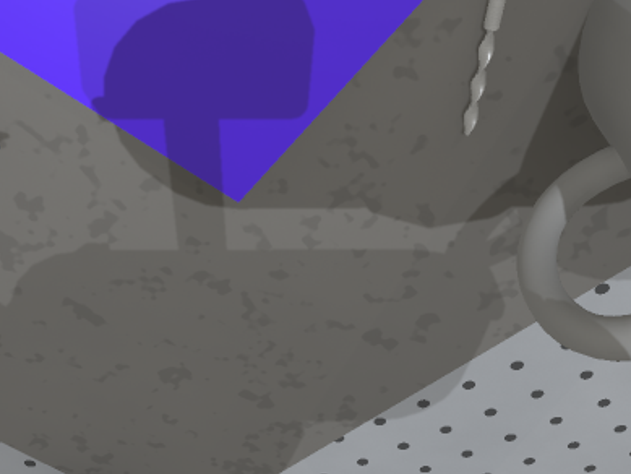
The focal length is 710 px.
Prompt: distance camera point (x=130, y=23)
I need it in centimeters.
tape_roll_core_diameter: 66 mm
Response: About 18.6 centimeters from the camera.

